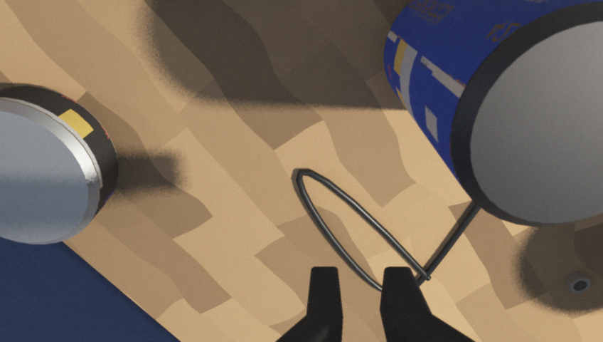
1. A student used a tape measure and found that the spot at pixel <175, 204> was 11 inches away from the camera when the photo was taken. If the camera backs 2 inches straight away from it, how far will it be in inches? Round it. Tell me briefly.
That comes to 13 inches.
